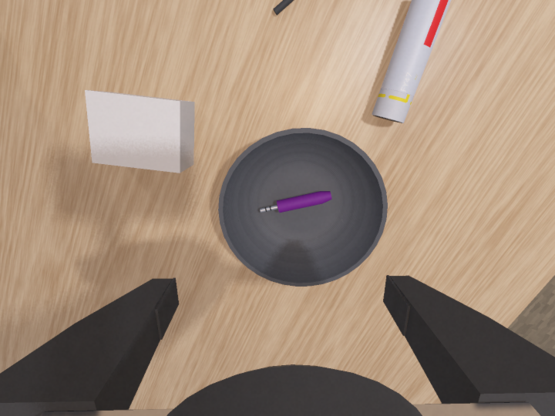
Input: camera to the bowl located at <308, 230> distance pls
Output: Roughly 227 millimetres from the viewpoint.
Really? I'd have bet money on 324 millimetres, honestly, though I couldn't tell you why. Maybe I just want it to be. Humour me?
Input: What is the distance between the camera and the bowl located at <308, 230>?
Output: I'd estimate 227 millimetres.
